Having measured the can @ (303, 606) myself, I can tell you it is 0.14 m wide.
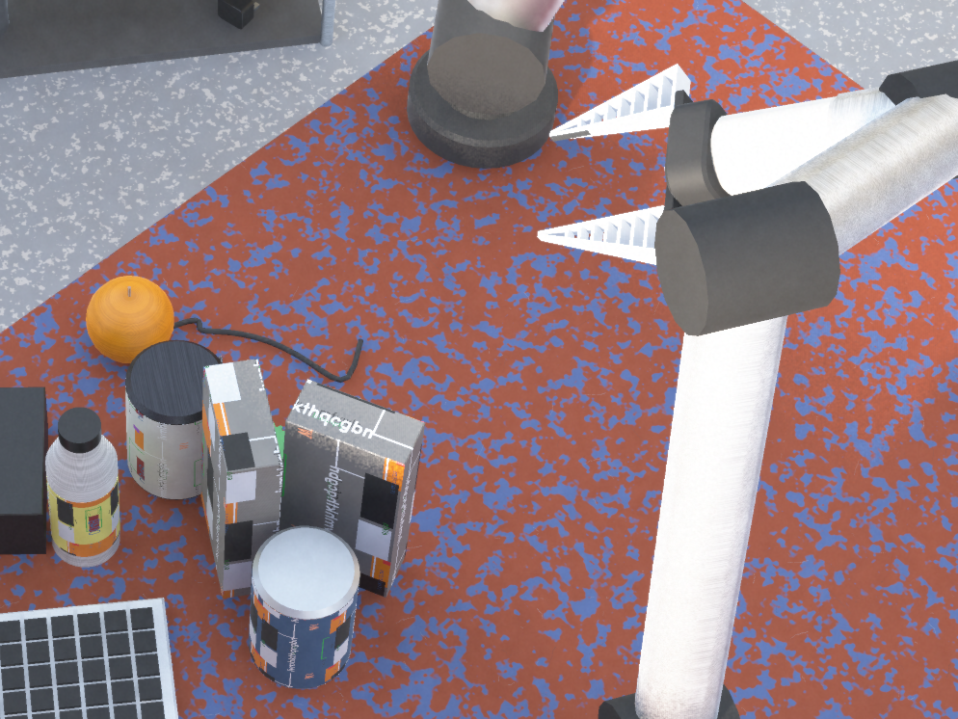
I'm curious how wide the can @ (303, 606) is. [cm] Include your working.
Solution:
Physical span = 14.0 cm (your figure)
There's nothing to calculate: the width is 14.0 cm.
